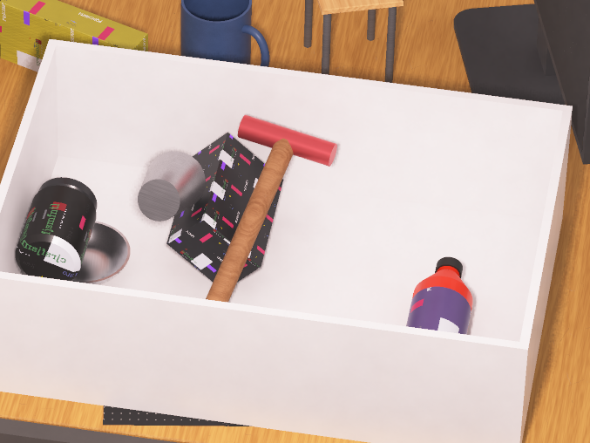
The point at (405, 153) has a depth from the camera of 4.69 m.
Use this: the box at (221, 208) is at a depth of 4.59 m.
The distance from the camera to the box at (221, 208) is 4.59 m.
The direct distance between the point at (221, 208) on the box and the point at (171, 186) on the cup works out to 0.11 m.
